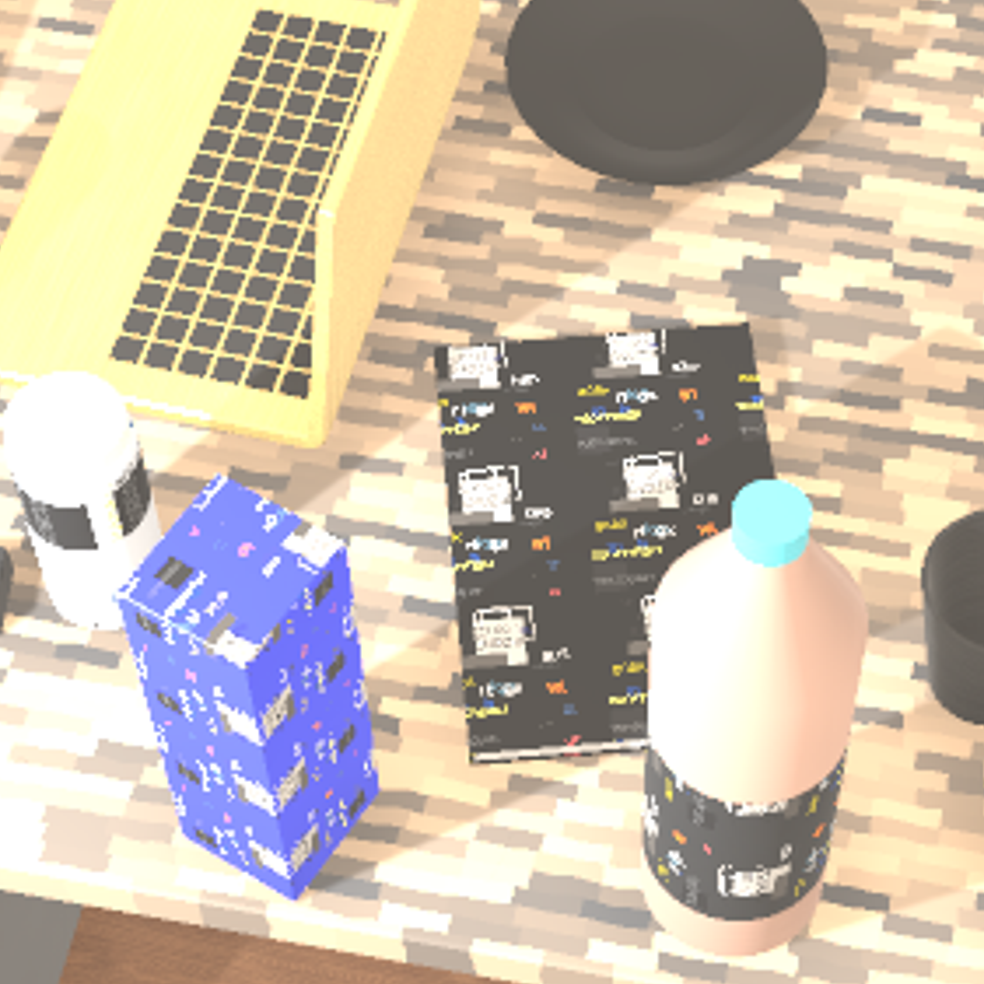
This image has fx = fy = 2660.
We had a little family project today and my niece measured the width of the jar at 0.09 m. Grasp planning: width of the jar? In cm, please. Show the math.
Actual size ≈ 9.0 cm (your figure)
So the width is 9.0 cm.
